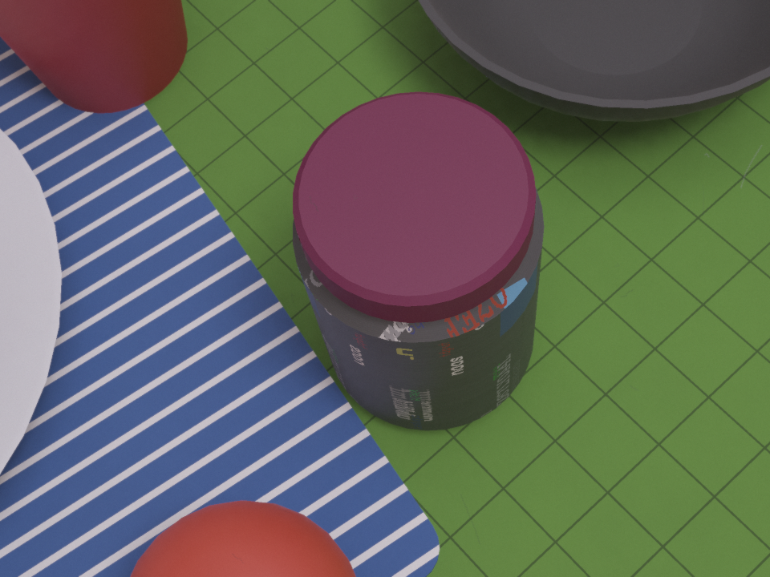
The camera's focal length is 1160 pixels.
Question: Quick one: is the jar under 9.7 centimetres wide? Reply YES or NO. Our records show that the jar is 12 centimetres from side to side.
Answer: NO

